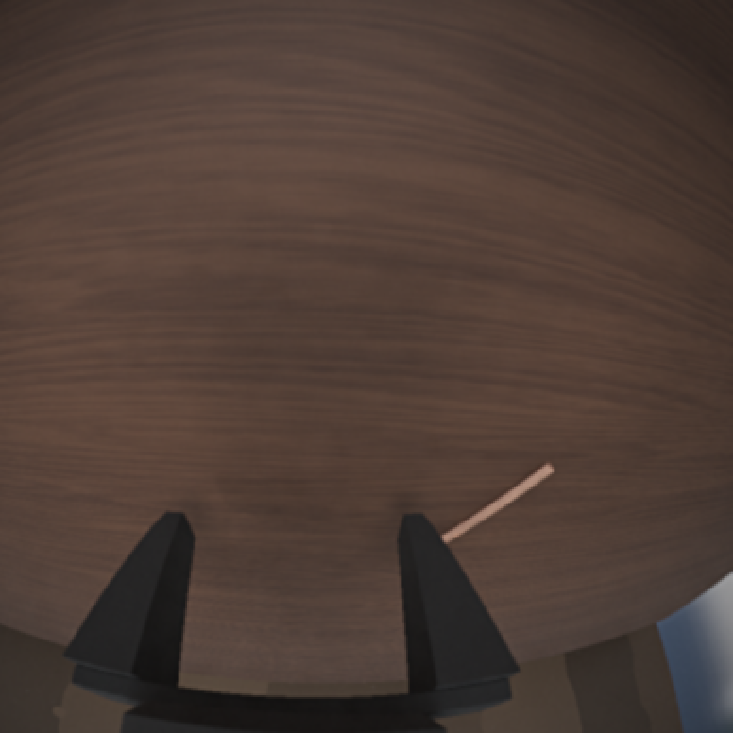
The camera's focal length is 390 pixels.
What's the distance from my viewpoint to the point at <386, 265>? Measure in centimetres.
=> 8.3 cm
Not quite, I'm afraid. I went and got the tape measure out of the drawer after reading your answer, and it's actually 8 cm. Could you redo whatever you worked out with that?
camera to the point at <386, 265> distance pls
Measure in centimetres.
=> 8 cm
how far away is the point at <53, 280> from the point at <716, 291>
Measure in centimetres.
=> 18.3 cm
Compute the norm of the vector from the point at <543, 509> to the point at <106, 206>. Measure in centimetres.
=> 17.7 cm
